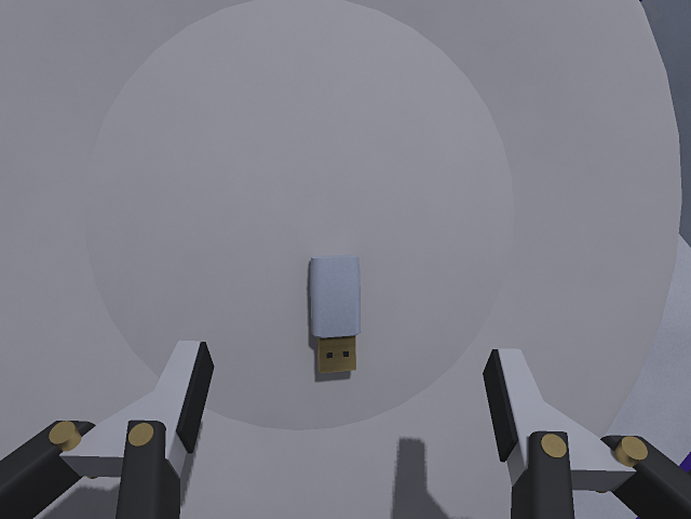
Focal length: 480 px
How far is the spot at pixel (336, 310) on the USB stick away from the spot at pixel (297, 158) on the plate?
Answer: 0.049 m
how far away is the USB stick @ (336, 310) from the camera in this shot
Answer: 0.149 m
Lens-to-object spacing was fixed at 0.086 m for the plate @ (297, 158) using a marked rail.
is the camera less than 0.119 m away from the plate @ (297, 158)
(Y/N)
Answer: Y
